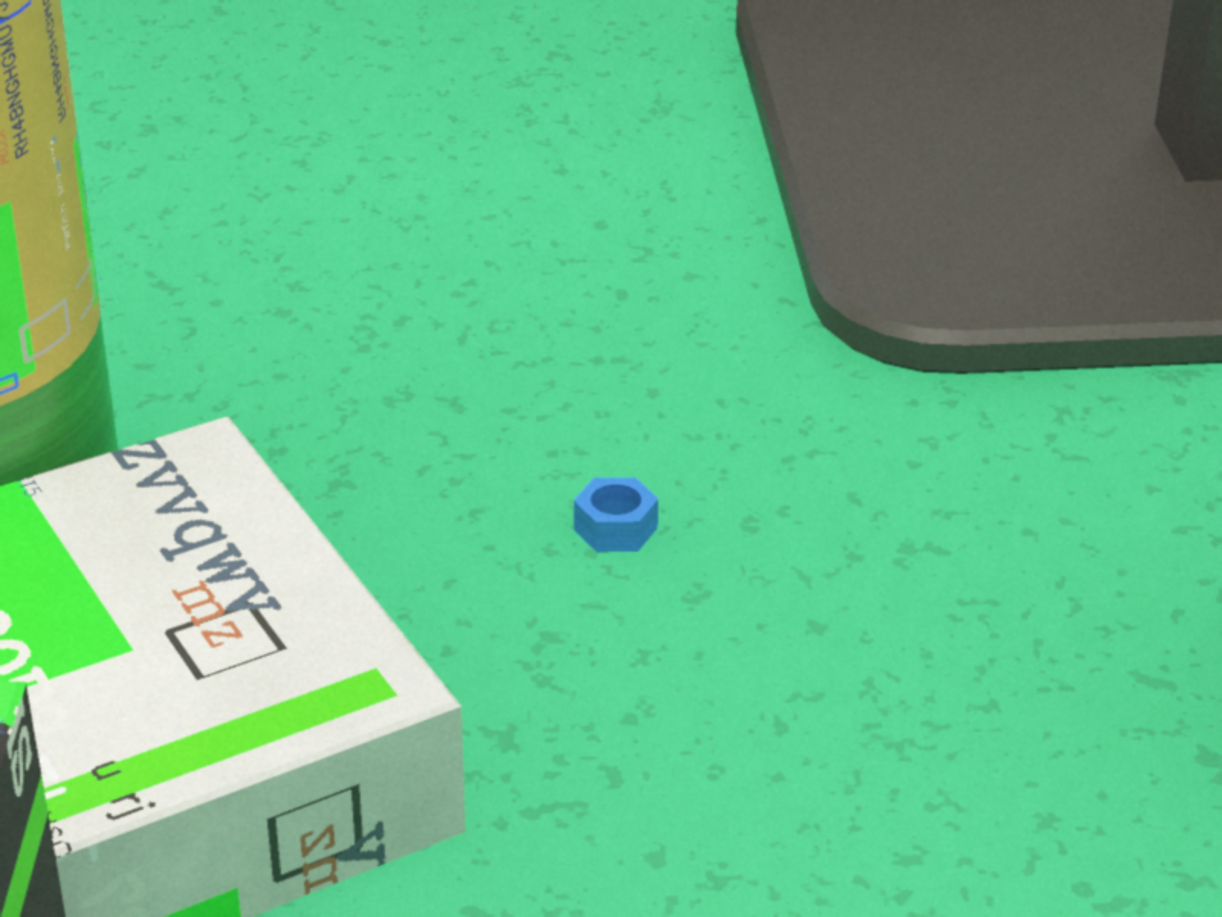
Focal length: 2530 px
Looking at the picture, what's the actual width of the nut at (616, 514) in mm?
14 mm.

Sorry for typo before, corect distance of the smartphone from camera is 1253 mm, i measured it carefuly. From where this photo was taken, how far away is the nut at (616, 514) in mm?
448 mm.

